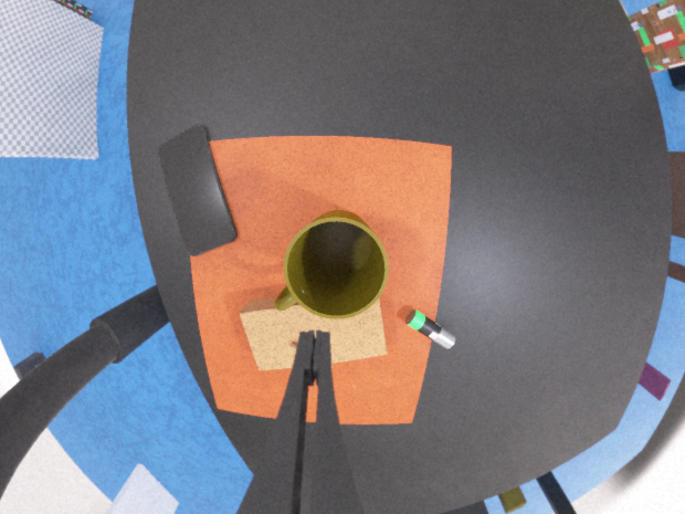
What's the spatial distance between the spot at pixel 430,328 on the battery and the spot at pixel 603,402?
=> 0.627 meters
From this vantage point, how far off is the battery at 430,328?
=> 0.308 meters
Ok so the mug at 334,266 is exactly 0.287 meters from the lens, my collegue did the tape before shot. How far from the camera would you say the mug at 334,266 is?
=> 0.287 meters
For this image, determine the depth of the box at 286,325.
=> 0.267 meters
